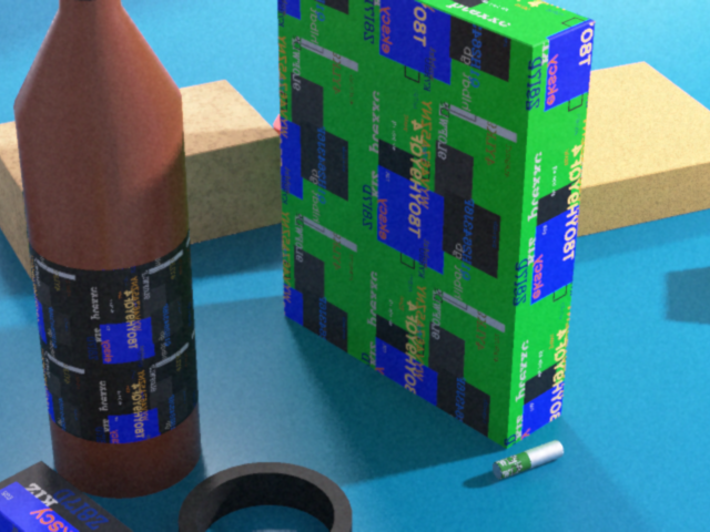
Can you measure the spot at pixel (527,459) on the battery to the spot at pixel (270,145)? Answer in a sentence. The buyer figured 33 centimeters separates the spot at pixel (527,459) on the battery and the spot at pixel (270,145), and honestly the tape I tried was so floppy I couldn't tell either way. As the crow flies, the spot at pixel (527,459) on the battery to the spot at pixel (270,145) is 33.5 centimeters.
